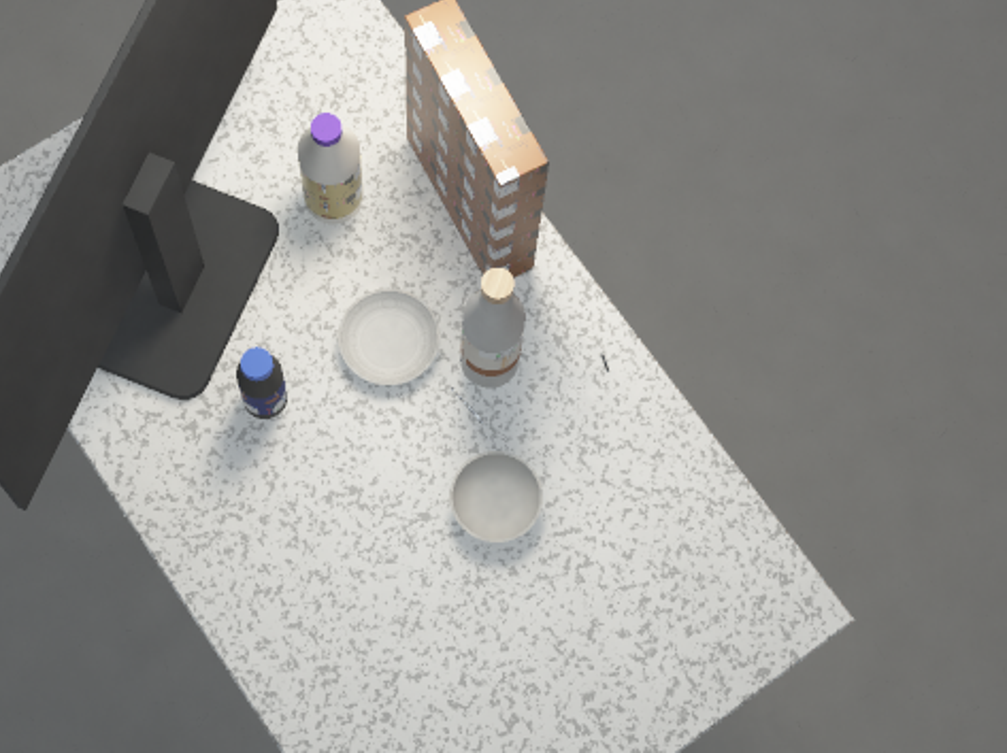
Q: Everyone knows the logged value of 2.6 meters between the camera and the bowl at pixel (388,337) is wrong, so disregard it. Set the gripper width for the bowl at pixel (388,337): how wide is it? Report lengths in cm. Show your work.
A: Depth ≈ 205.0 cm
Opposite edges: (339, 337), (439, 337)
Size in pixels = 439 − 339 = 100 px
Focal length ≈ 2020 px
Actual size = depth × size in pixels ÷ focal length = 205.0 × 100 ÷ 2020 = 10.1 cm
